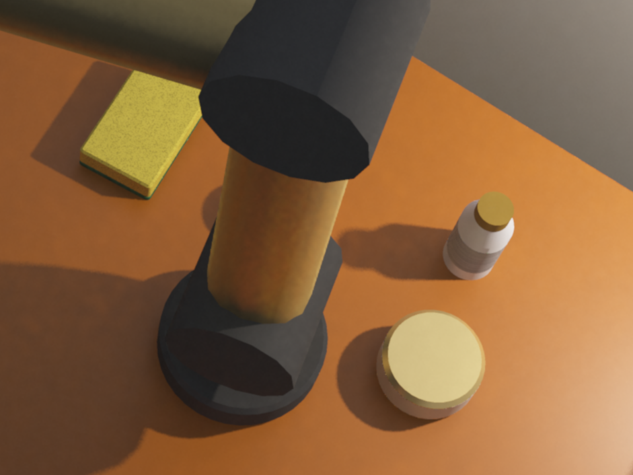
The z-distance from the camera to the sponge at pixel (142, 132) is 150.2 cm.
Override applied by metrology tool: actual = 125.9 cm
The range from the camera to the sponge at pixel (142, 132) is 125.9 cm.
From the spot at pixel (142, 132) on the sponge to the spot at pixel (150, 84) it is 3.9 cm.
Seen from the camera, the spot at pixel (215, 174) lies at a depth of 128 cm.
